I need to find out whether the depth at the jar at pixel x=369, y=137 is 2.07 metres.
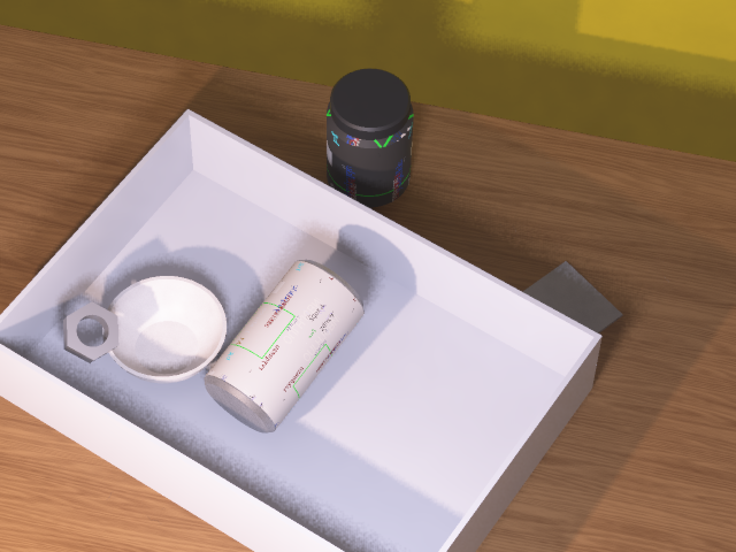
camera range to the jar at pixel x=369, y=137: 1.76 metres
